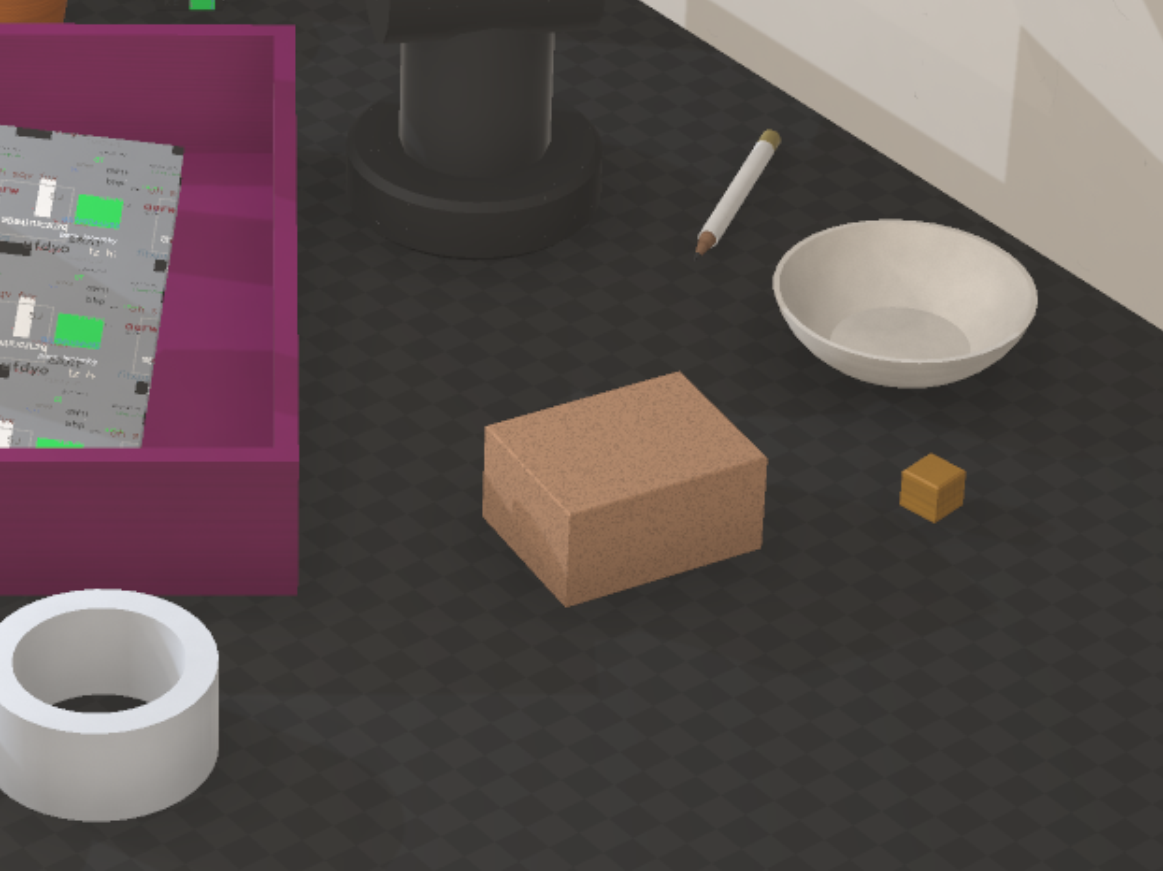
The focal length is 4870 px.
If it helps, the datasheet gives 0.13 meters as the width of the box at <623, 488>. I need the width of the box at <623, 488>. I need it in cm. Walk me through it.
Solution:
Real span ~ 13.0 cm, as given
Answer: 13.0 cm
